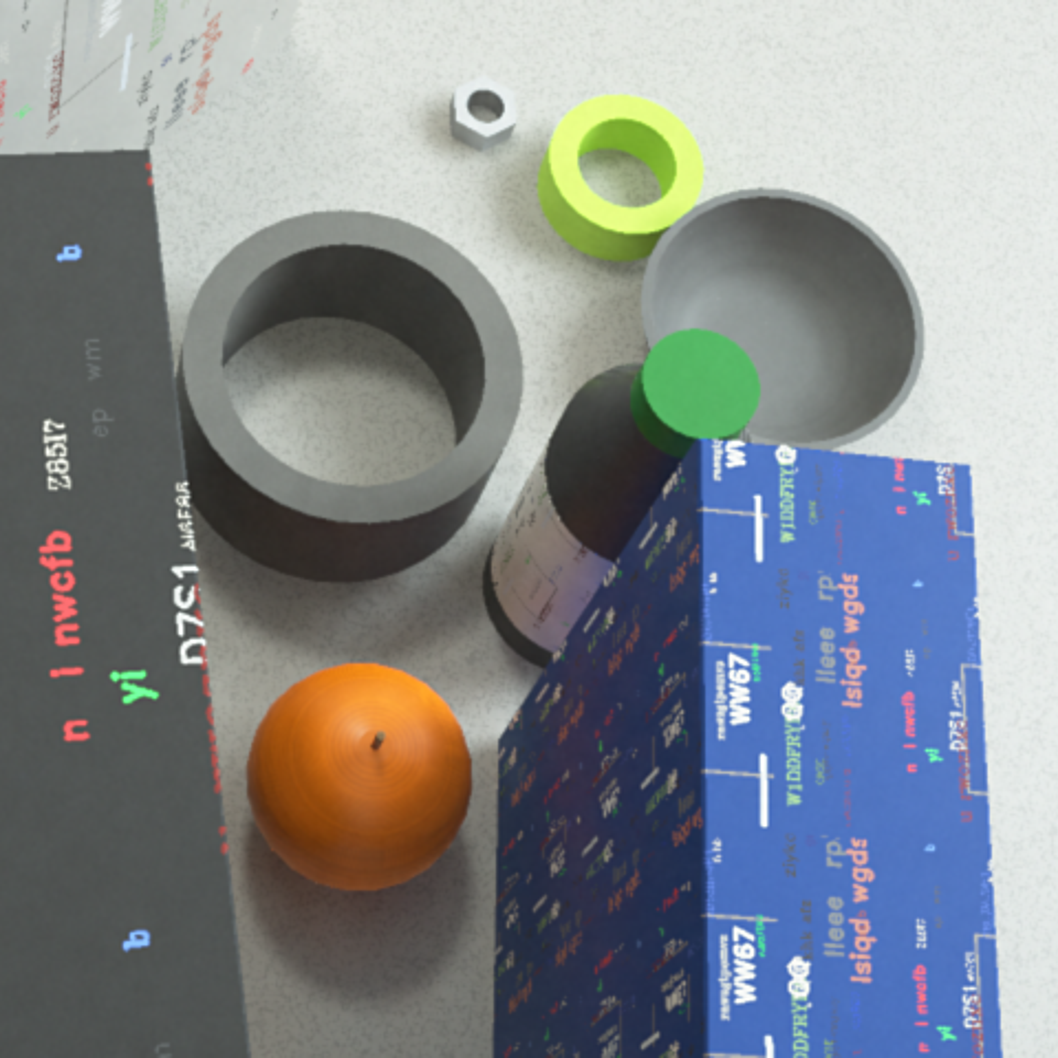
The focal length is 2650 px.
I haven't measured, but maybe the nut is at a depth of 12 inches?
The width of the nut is 0.8 inches.
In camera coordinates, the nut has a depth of 33.2 inches.
